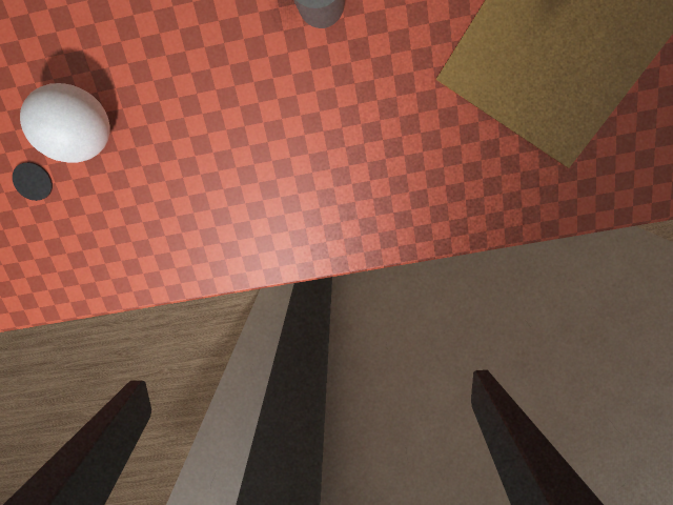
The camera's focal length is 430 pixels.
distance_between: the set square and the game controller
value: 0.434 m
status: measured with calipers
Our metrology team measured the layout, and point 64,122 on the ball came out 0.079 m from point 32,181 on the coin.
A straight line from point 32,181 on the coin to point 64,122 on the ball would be 0.079 m long.
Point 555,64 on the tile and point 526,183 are 0.073 m apart.
